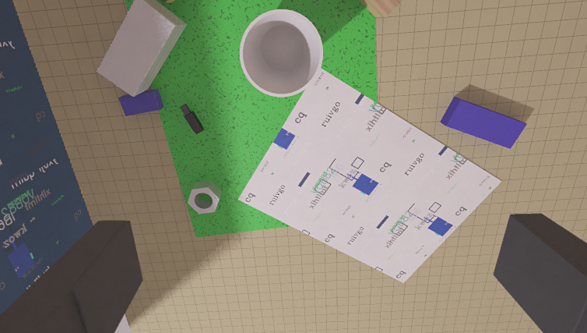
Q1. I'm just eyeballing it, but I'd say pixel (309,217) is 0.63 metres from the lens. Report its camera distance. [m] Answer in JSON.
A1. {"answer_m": 0.49}

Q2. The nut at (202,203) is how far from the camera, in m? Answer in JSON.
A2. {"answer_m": 0.46}

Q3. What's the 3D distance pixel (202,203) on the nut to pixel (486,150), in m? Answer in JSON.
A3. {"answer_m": 0.39}

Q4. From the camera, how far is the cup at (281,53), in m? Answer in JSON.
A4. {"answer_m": 0.39}

